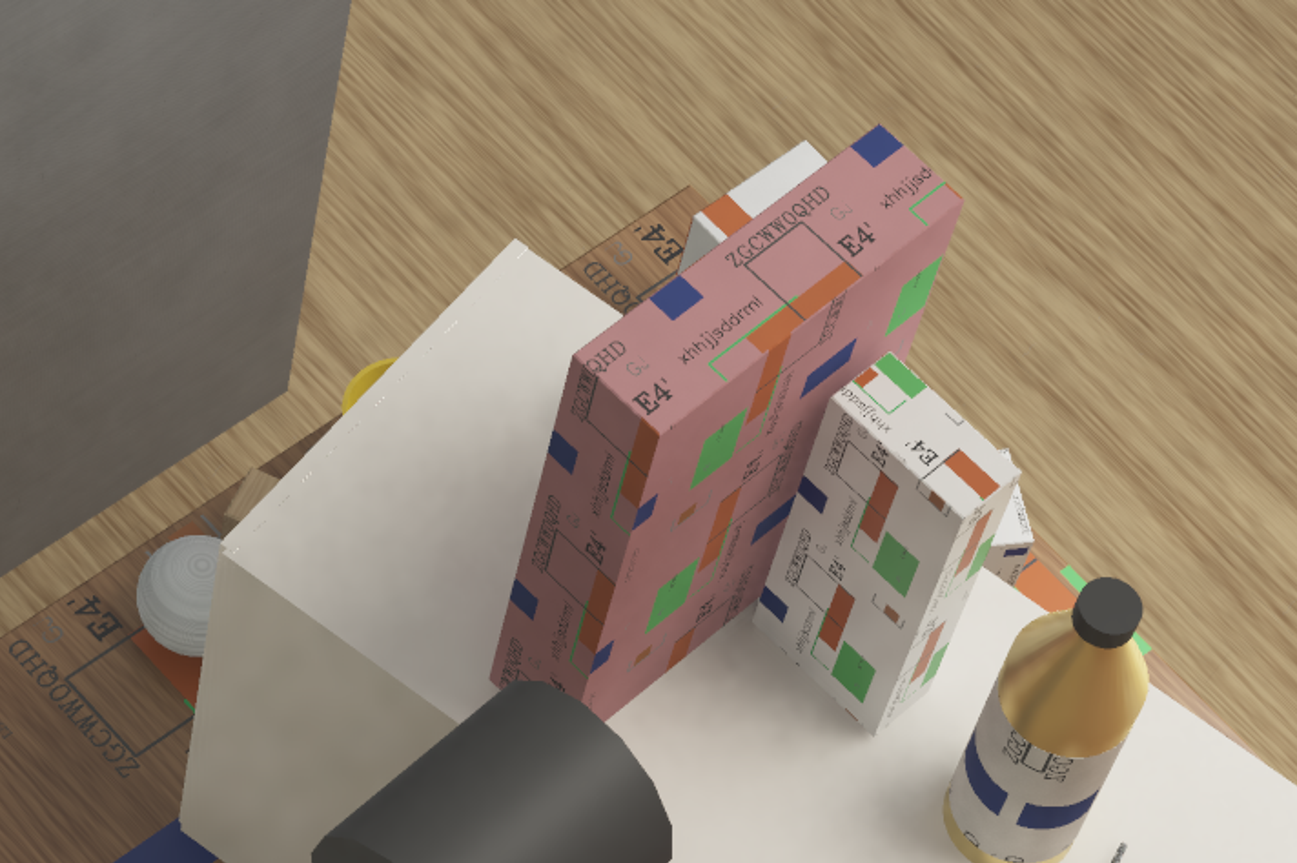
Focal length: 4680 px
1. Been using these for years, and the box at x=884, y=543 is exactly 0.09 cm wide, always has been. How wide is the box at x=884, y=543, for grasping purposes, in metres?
About 0.09 m, going by the photo. Is 0.09 cm a typo?
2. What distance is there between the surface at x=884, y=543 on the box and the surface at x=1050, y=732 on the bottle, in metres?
0.12 m.
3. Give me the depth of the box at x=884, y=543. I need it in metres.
2.17 m.
